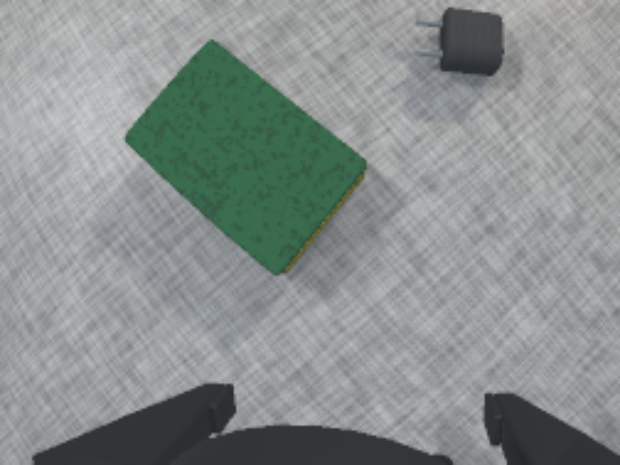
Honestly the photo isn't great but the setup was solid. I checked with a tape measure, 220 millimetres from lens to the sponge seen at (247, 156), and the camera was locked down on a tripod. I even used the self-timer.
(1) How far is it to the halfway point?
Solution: That comes to 110 millimetres.
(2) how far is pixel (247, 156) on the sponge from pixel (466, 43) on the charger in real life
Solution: Measured point to point, pixel (466, 43) on the charger and pixel (247, 156) on the sponge are 124 millimetres apart.
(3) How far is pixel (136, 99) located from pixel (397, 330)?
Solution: As the crow flies, pixel (136, 99) to pixel (397, 330) is 191 millimetres.
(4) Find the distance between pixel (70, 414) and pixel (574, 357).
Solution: The 3D distance between pixel (70, 414) and pixel (574, 357) comes to 288 millimetres.
